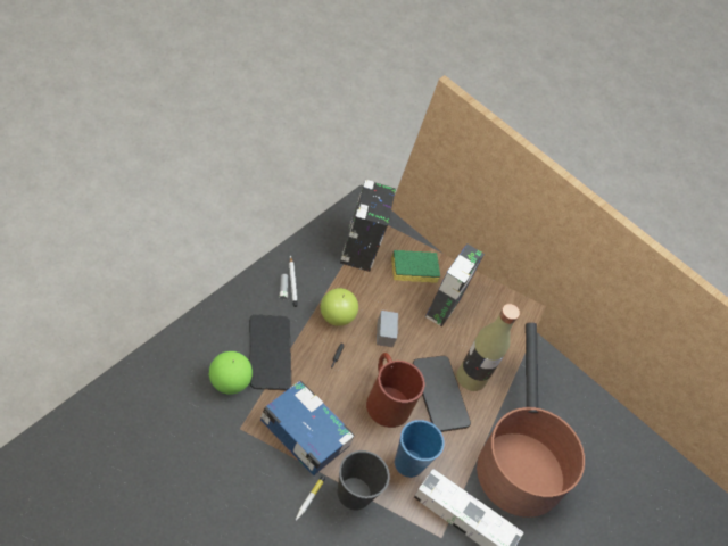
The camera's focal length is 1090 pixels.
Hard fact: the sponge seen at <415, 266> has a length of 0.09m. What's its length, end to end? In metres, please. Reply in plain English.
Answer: The overall length of the sponge seen at <415, 266> works out to 0.09m.
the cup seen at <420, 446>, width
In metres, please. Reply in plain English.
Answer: In reality, the cup seen at <420, 446> is 0.09m wide.
